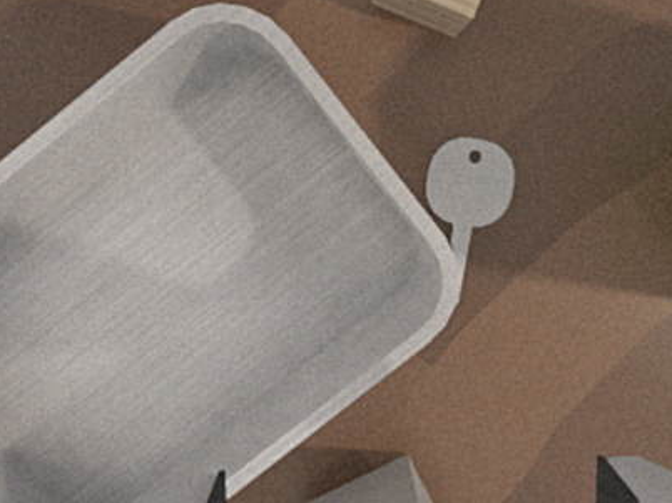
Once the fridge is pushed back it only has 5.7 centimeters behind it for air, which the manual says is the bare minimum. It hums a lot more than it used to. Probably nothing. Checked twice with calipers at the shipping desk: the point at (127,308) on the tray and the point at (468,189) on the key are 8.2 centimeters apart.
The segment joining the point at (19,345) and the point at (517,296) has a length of 11.5 centimeters.
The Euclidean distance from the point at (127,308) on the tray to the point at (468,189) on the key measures 8.2 centimeters.
